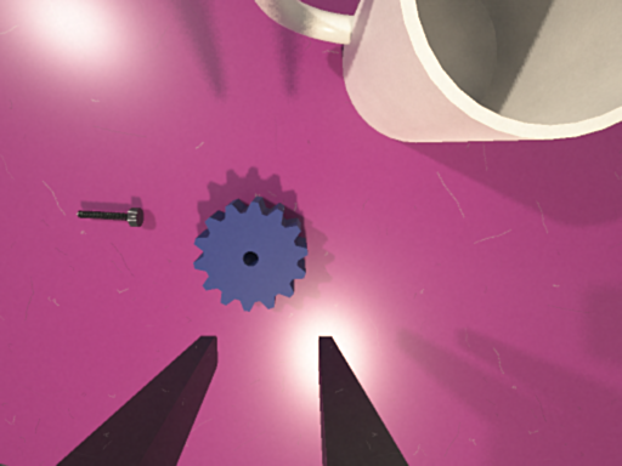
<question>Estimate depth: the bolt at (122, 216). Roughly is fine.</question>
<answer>Somewhere near 7 inches.</answer>
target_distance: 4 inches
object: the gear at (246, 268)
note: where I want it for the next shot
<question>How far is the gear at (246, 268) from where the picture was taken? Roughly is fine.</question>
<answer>I'd estimate 7 inches.</answer>
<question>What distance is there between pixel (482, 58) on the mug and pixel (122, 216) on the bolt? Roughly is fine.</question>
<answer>~7 inches</answer>
